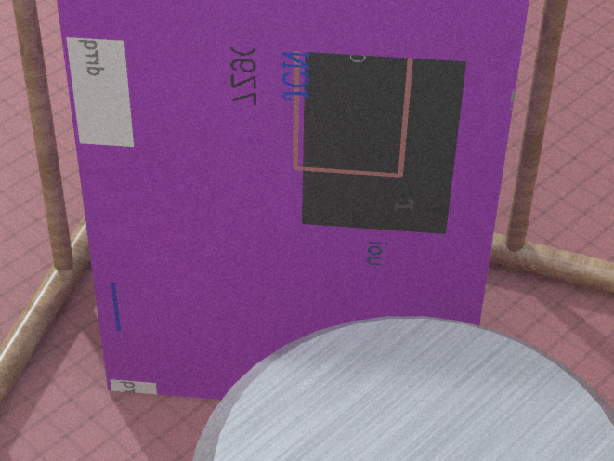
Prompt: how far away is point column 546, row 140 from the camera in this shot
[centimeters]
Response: 45 cm

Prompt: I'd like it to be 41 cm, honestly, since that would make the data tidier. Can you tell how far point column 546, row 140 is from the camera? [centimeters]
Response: 45 cm

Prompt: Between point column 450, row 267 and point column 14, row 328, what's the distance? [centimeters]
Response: 12 cm

